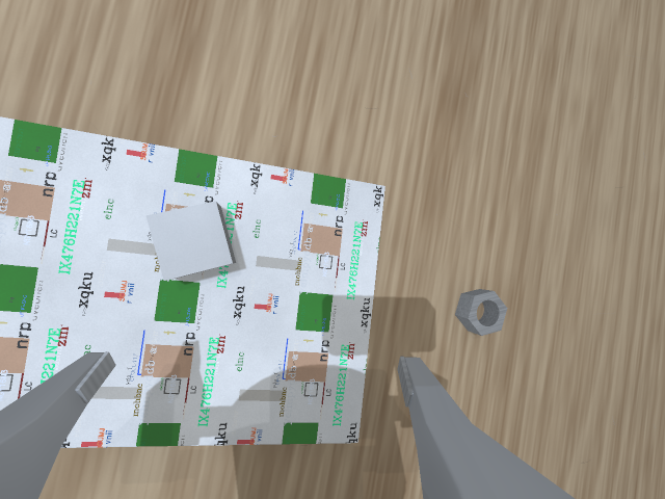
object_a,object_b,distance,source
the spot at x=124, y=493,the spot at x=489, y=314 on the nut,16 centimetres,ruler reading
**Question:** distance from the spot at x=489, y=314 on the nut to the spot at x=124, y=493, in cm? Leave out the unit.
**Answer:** 16

